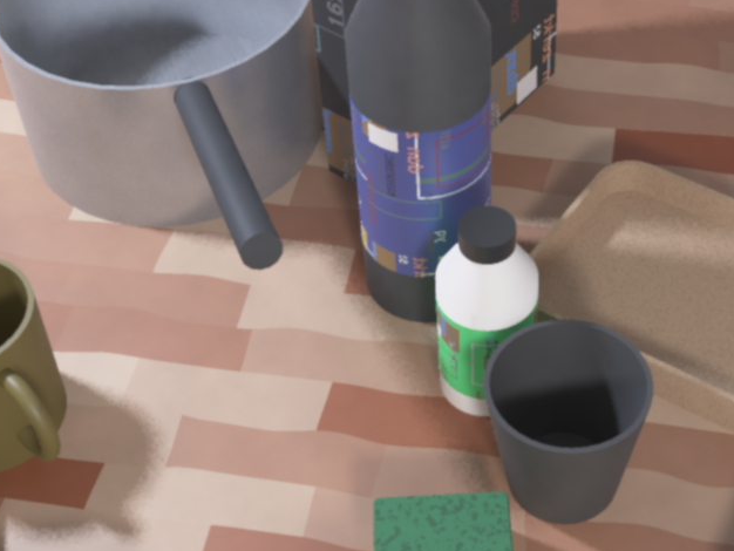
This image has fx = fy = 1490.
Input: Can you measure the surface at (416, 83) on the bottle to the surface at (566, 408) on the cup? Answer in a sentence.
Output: I get 196 millimeters.
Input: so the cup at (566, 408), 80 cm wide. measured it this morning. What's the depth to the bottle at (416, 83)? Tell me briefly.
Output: Maybe 745 millimeters.
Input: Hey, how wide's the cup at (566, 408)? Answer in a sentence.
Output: 80 cm can't be right. It looks like about 80 millimeters.
